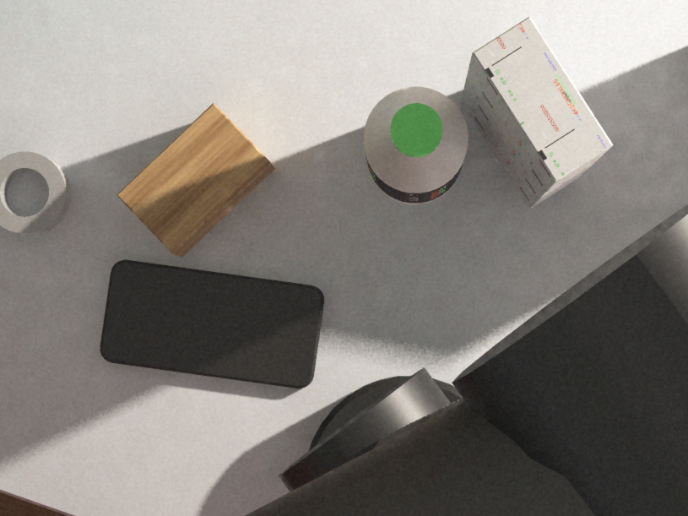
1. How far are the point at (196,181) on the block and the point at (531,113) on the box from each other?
roughly 25.1 centimeters
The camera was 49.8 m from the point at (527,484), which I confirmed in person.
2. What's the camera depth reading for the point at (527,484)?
49.8 m can't be right. It looks like about 49.8 centimeters.
